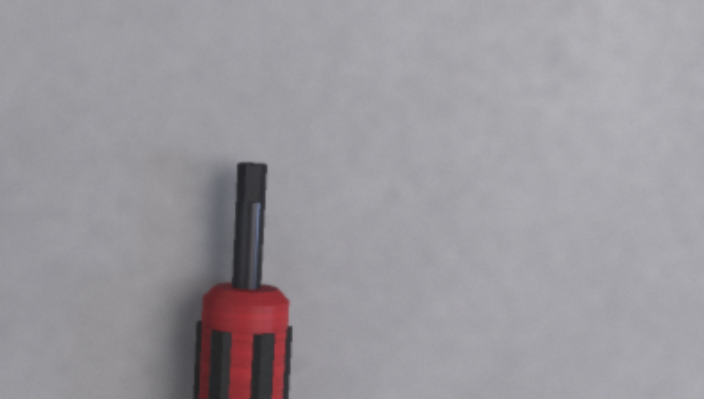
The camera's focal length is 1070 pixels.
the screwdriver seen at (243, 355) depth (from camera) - 27 cm
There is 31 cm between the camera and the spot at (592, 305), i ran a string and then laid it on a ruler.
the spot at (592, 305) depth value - 31 cm
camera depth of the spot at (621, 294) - 31 cm
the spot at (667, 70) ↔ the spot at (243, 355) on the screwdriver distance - 14 cm
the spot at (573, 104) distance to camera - 30 cm
